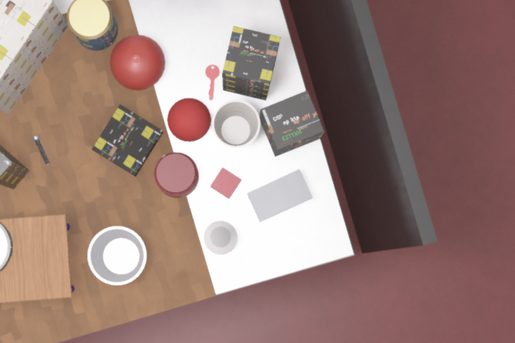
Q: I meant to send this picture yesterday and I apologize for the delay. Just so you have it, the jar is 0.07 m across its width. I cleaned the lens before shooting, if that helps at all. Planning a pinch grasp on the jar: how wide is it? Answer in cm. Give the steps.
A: True span ≈ 7.0 cm, as given
Answer: 7.0 cm
